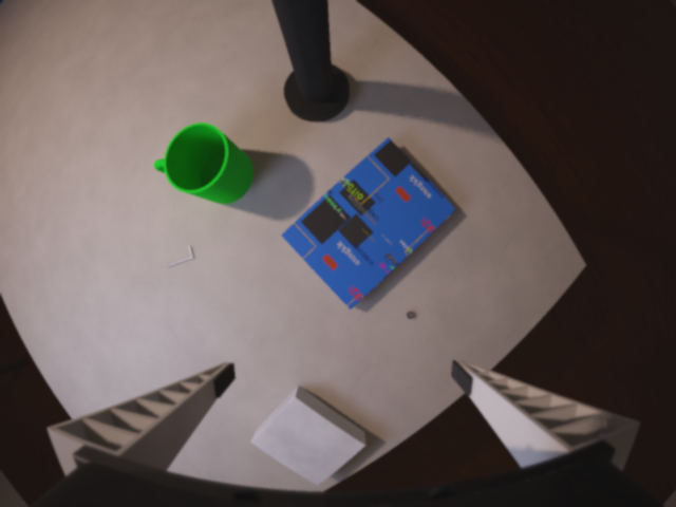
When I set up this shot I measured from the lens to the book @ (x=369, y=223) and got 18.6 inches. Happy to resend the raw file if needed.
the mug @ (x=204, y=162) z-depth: 19.5 inches
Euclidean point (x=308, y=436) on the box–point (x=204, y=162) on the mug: 19.5 inches
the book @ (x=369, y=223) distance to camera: 18.6 inches
